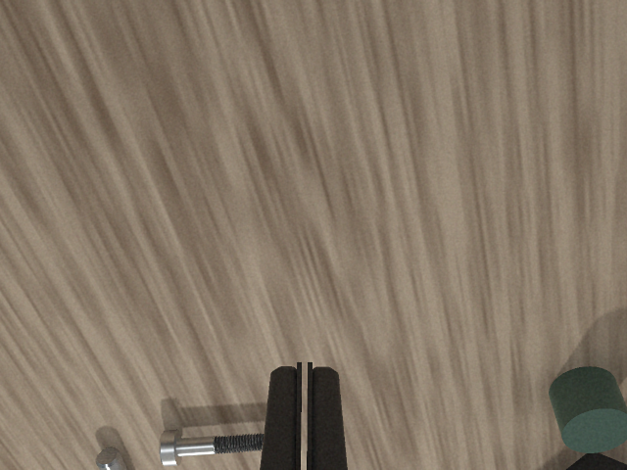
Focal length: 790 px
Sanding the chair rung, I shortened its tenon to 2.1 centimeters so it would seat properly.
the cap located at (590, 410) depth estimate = 30.3 centimeters.
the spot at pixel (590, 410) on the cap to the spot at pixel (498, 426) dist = 5 centimeters.
